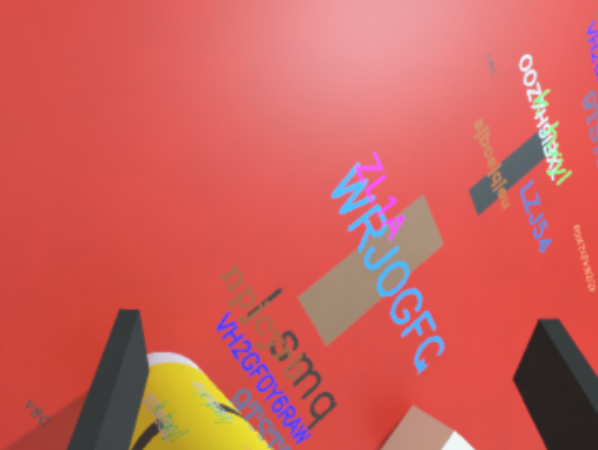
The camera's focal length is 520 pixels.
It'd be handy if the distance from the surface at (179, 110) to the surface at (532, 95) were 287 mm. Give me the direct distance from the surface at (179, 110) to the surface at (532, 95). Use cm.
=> 25.1 cm
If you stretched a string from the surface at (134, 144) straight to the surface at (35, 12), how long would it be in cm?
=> 6.5 cm
